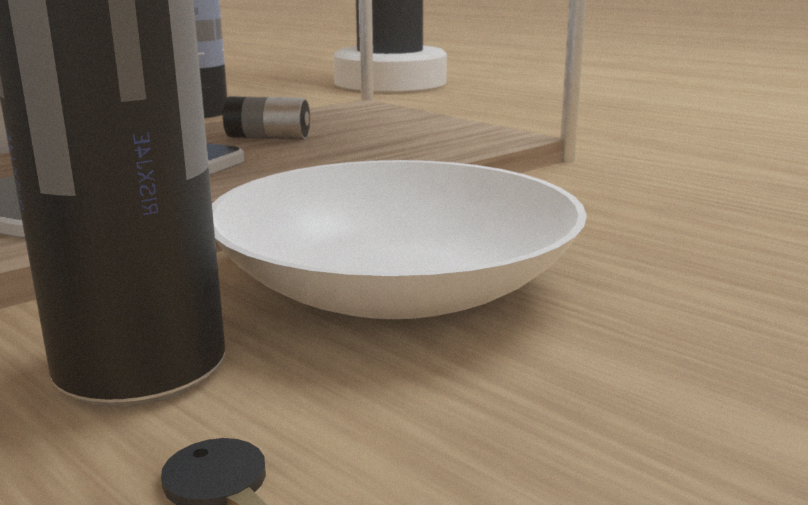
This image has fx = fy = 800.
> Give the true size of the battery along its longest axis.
54 millimetres.
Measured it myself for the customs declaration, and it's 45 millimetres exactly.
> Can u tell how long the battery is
45 millimetres.
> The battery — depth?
412 millimetres.
